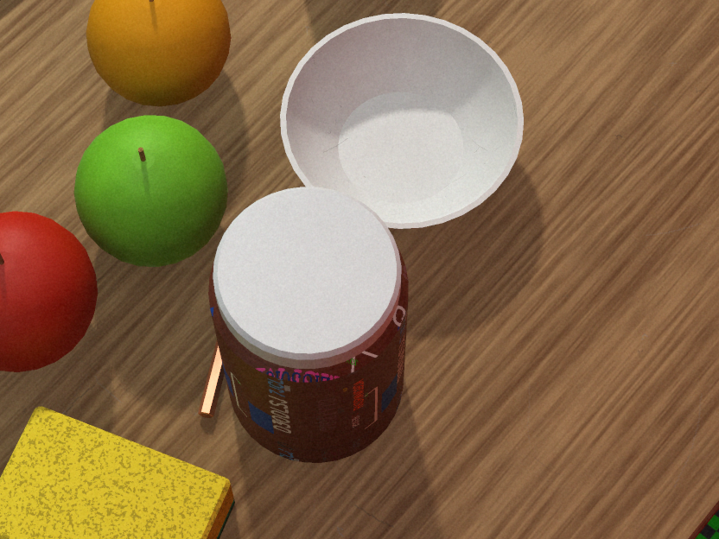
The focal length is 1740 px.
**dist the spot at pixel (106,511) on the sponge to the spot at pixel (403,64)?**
My estimate is 284 millimetres.

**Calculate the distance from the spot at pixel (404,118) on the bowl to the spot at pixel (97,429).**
Close to 234 millimetres.

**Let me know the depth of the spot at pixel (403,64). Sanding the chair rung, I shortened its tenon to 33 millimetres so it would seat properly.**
Roughly 915 millimetres from the viewpoint.

